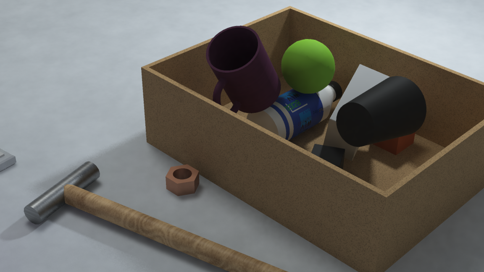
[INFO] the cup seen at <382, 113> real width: 7 centimetres
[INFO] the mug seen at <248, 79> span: 12 centimetres
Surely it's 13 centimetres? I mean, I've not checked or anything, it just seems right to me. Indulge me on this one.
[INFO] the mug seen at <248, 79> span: 12 centimetres
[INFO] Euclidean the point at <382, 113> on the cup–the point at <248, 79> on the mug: 19 centimetres
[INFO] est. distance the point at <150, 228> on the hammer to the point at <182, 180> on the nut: 10 centimetres
